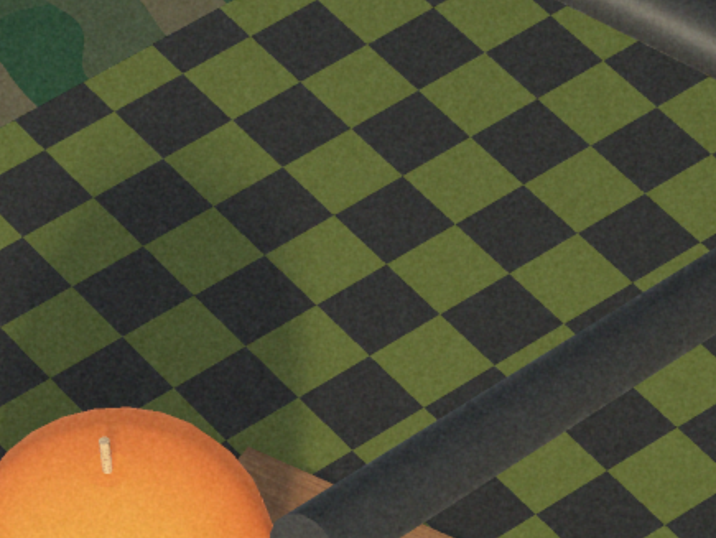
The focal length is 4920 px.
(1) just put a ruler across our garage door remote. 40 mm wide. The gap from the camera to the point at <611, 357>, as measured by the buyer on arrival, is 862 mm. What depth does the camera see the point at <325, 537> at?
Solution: 800 mm
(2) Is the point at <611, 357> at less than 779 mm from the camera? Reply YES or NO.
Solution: NO
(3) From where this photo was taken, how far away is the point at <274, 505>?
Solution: 1217 mm
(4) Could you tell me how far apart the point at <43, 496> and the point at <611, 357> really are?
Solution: 298 mm
